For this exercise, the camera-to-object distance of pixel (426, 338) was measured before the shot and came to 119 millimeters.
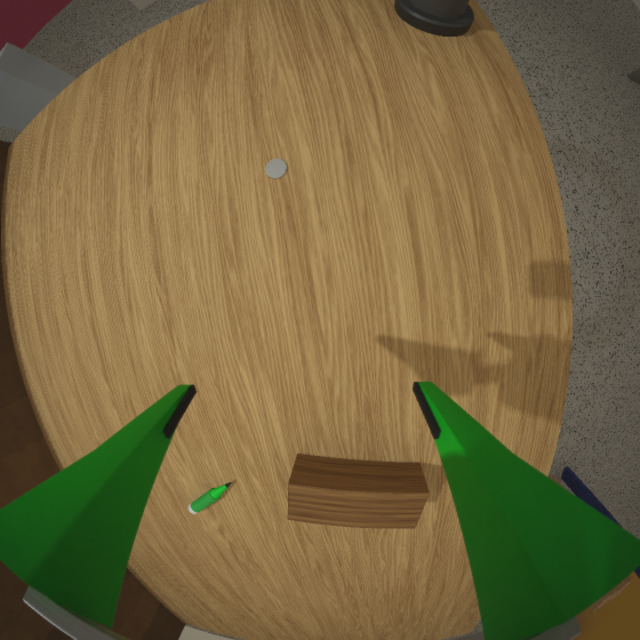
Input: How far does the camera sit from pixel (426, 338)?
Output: 119 millimeters.
